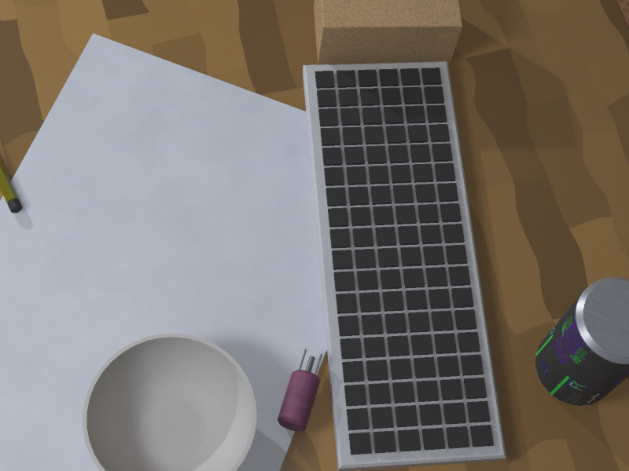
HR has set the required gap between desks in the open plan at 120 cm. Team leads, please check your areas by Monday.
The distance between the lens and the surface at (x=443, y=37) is 98 cm.
